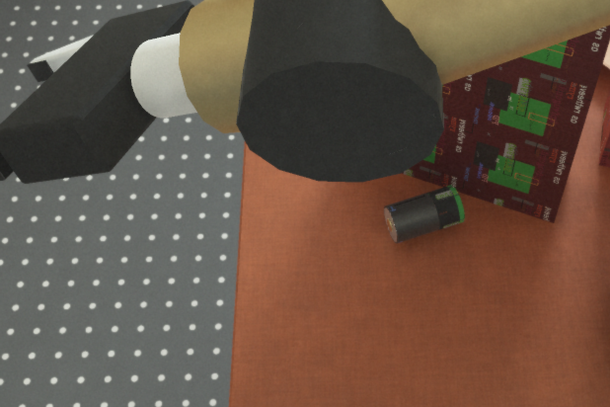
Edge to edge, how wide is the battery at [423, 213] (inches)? 1.3 inches
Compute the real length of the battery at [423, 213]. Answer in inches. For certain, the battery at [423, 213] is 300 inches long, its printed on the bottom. 300 inches can't be right. It looks like about 2.6 inches.
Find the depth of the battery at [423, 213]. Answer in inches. 32.7 inches
